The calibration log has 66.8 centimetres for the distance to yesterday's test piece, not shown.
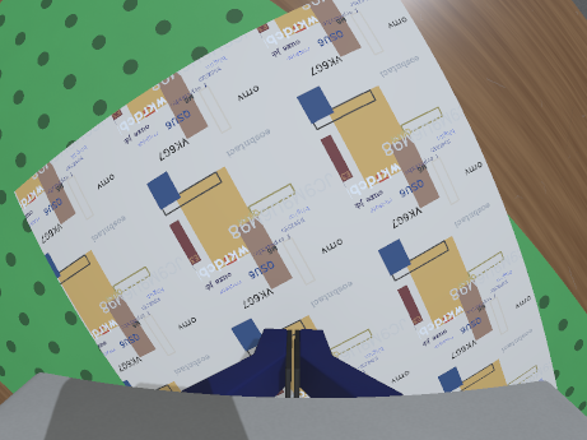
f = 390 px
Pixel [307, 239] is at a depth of 16.8 centimetres.
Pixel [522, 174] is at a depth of 16.8 centimetres.
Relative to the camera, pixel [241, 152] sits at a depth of 16.3 centimetres.
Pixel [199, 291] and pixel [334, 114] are 9.8 centimetres apart.
